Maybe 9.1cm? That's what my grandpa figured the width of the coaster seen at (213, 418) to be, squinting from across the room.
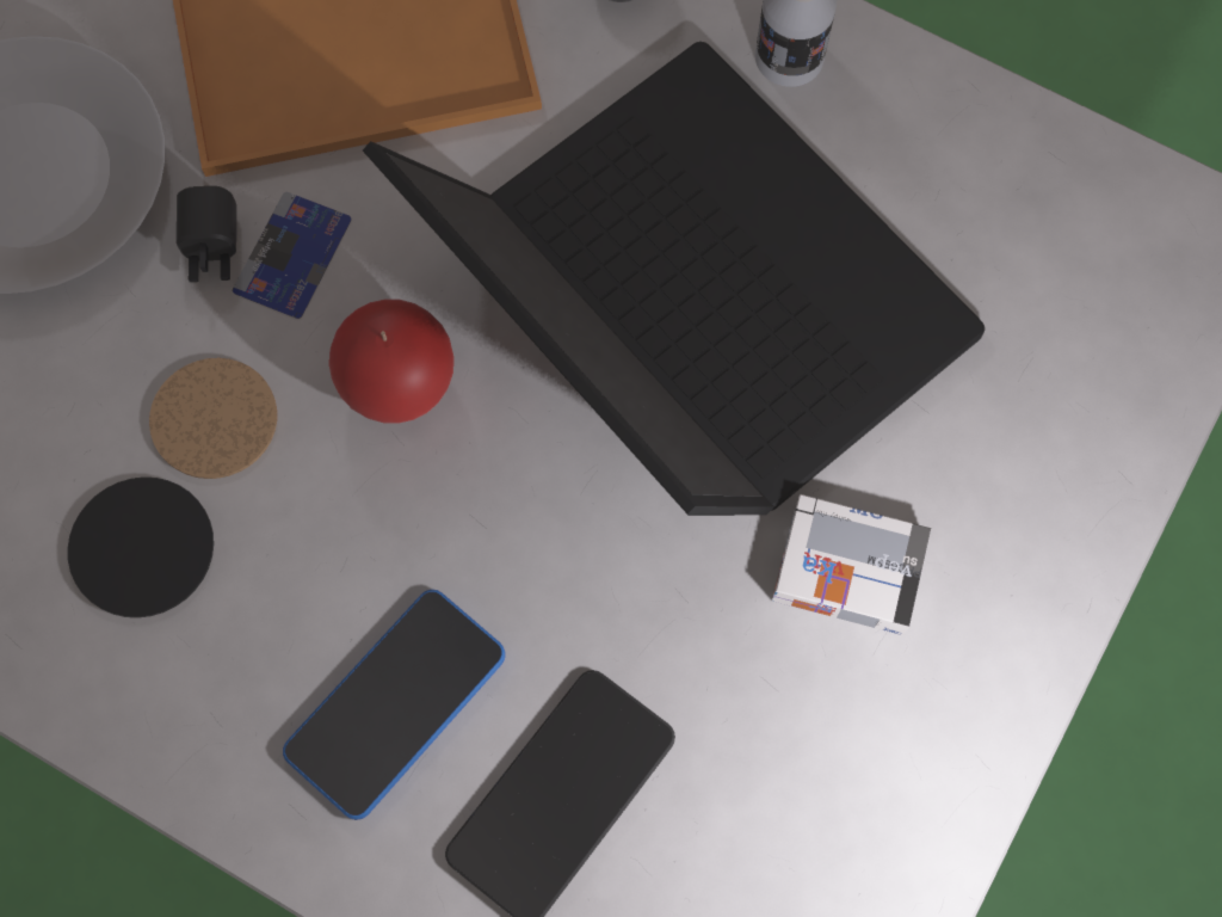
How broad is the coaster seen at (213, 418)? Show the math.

Distance from the camera ≈ 116.8 cm
Edge pixels: (149, 418), (276, 418)
Size in pixels = 276 − 149 = 127 px
Focal length ≈ 1710 px
True size = distance from the camera × size in pixels ÷ focal length = 116.8 × 127 ÷ 1710 = 8.7 cm
